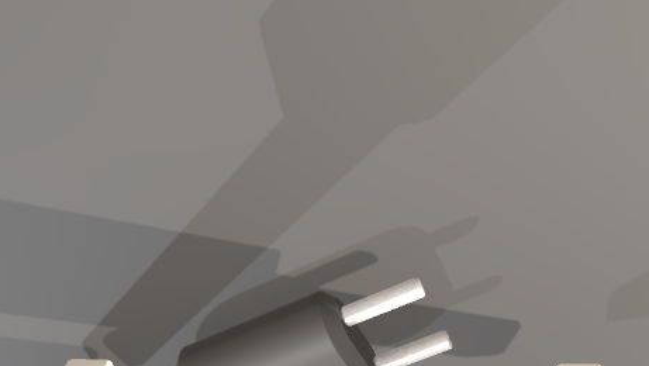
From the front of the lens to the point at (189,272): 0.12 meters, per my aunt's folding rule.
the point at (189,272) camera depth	0.12 meters
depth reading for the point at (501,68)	0.1 meters
